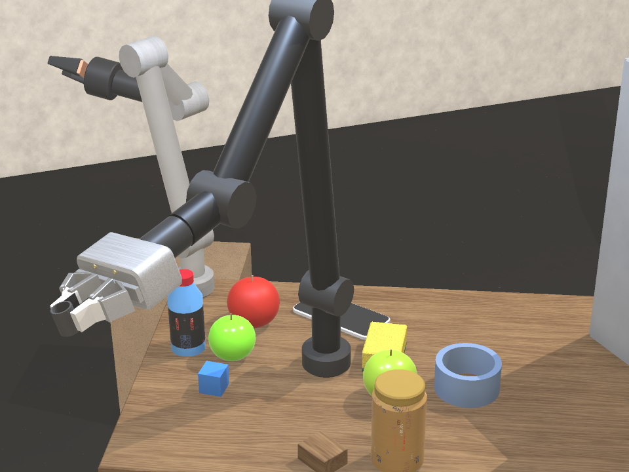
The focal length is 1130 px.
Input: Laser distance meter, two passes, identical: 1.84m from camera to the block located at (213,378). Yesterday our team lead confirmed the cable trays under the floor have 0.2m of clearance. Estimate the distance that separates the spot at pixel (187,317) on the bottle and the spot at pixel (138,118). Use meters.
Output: 3.41m.
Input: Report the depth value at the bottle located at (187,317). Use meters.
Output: 1.92m.
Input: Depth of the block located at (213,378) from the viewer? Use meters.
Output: 1.84m.
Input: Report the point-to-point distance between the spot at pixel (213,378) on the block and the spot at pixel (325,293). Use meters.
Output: 0.23m.
